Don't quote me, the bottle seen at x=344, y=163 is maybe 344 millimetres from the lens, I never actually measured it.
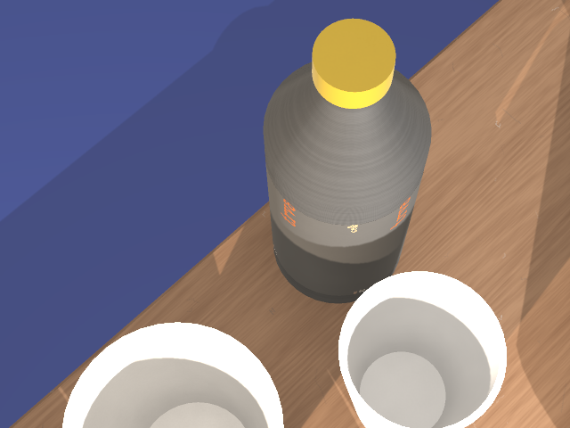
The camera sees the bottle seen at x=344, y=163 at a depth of 394 millimetres.
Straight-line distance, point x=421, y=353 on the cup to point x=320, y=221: 128 millimetres.
